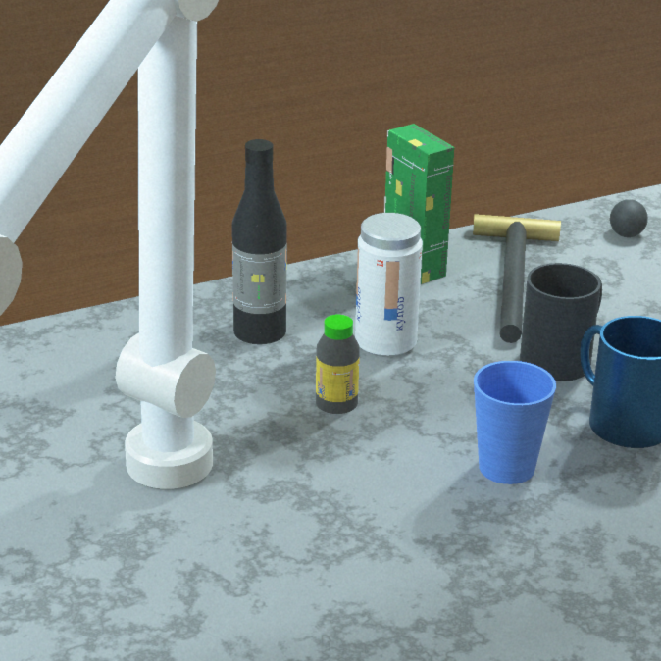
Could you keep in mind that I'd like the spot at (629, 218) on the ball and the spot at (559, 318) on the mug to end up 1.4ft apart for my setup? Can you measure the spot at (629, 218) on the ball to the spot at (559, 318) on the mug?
1.2ft

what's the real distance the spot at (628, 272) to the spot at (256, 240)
1.7ft

